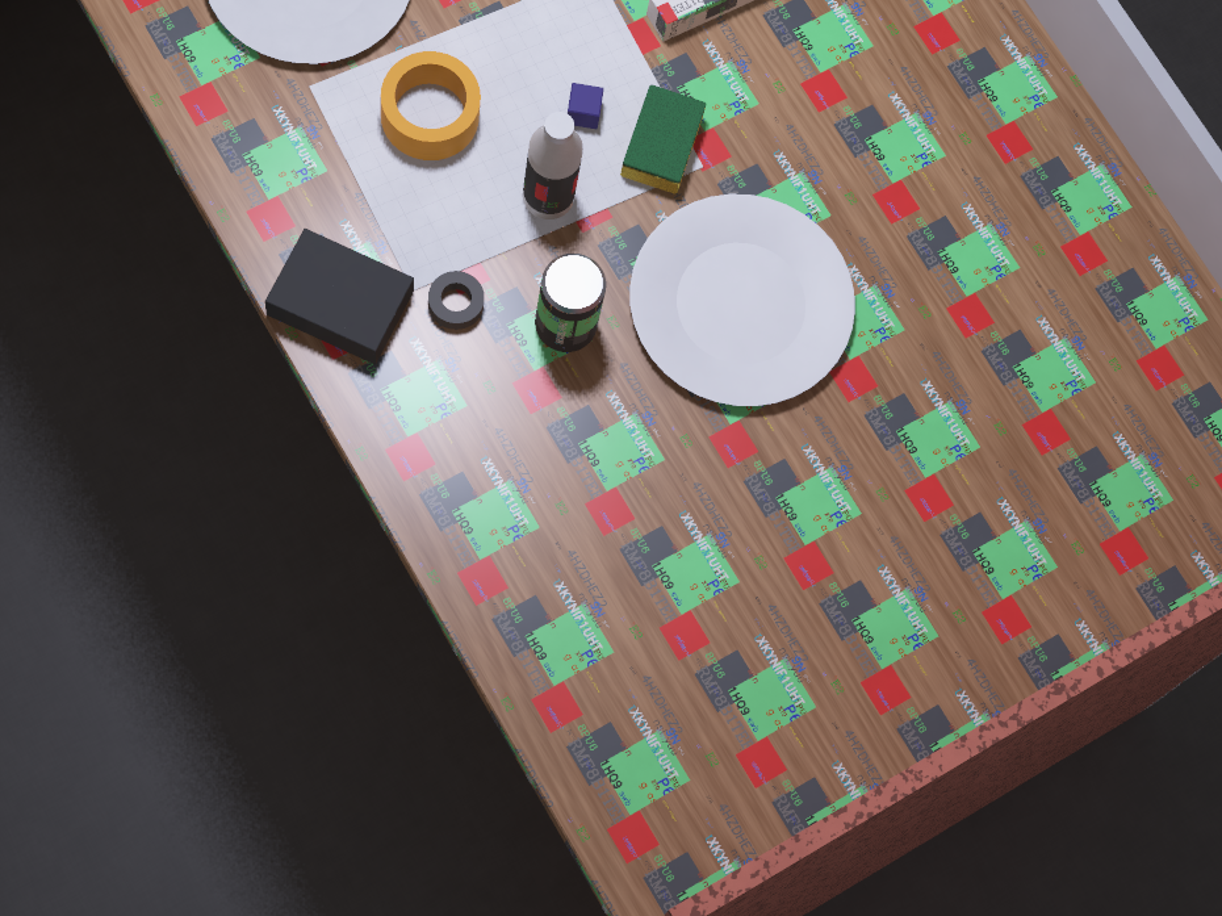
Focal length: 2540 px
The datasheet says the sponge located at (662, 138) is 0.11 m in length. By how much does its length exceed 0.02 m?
0.09 m
